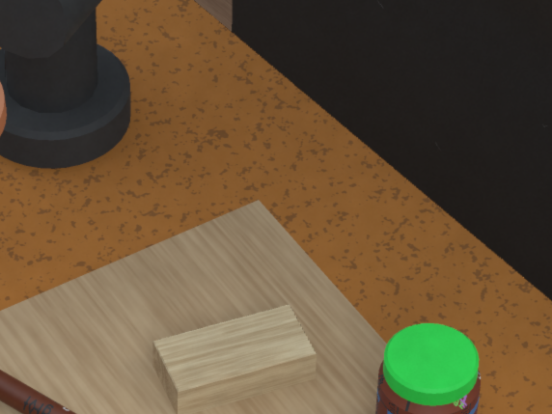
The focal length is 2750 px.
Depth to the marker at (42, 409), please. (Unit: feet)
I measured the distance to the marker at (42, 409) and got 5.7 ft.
5.7
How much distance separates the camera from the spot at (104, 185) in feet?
6.3
